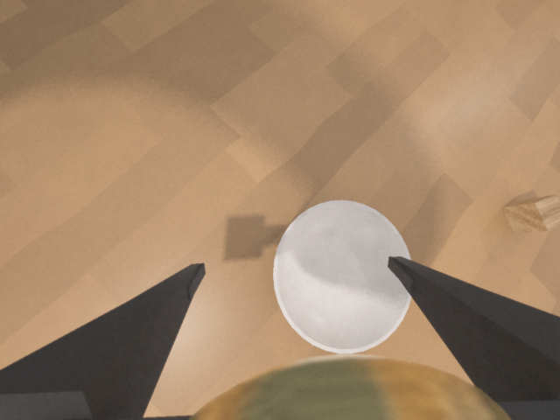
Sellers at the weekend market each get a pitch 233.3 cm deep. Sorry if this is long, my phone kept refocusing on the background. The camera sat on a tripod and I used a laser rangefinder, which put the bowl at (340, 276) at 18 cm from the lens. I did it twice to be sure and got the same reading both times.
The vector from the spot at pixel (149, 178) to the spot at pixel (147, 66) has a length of 9.9 cm.
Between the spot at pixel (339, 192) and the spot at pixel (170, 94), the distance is 16.7 cm.
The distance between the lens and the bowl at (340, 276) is 18 cm.
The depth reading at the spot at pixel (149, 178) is 17.3 cm.
